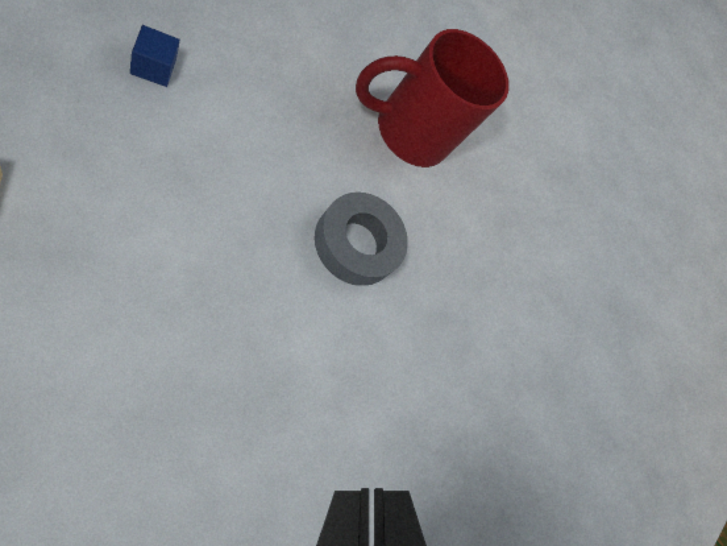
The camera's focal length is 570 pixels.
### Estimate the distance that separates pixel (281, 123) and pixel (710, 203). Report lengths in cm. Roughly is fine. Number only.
49

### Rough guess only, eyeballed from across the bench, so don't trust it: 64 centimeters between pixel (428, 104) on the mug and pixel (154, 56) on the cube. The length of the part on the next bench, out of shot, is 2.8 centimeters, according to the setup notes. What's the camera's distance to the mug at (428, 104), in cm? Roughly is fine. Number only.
40

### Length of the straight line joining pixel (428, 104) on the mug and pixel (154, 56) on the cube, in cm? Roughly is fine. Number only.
19

